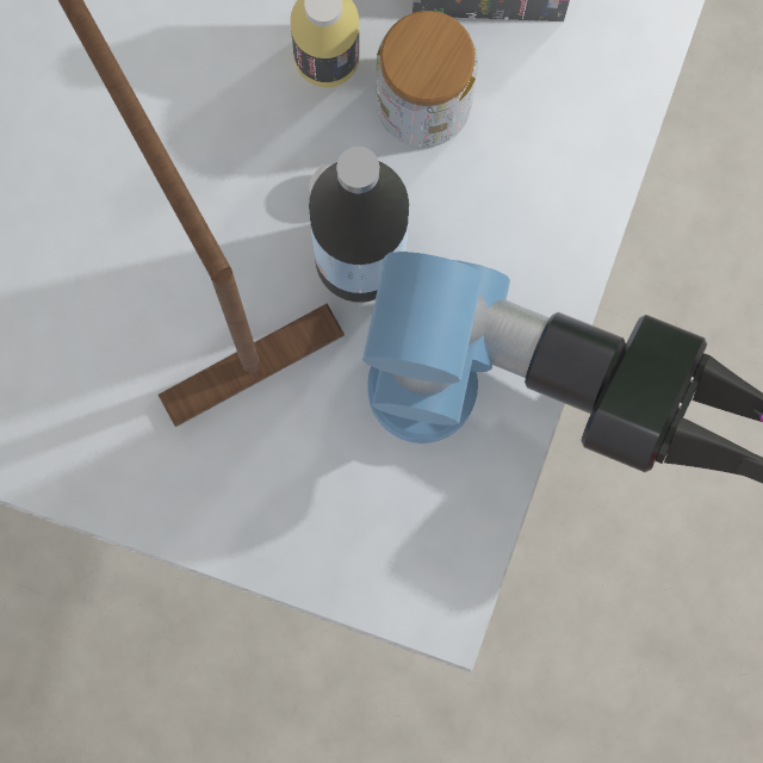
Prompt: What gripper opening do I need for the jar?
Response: approximately 0.08 m

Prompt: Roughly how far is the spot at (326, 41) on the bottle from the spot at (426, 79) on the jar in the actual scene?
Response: approximately 0.09 m

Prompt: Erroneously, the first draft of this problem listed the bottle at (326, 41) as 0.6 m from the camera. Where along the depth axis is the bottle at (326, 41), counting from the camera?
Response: approximately 1.74 m

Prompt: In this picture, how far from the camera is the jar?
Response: approximately 1.71 m

